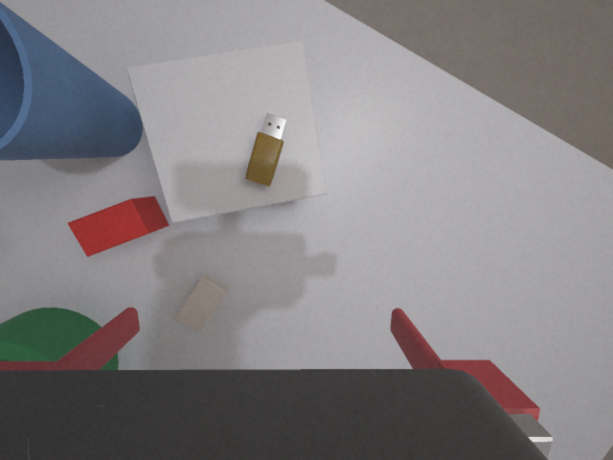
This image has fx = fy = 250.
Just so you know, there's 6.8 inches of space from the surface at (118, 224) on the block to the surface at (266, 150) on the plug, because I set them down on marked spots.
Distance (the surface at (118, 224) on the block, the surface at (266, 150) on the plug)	6.8 inches
